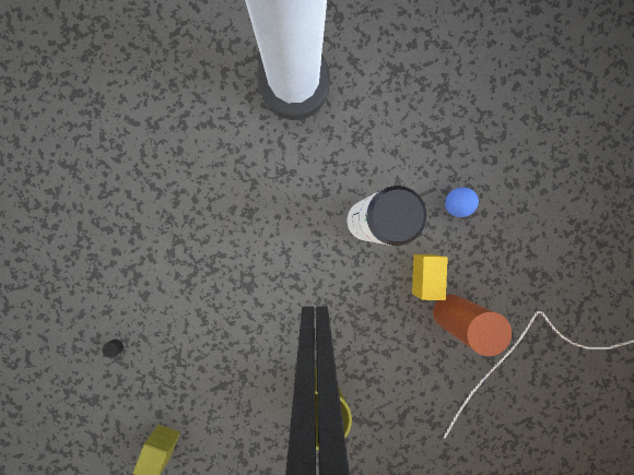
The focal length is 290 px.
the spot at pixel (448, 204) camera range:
37 cm
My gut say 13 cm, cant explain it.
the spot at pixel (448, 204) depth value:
37 cm
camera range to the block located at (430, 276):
36 cm
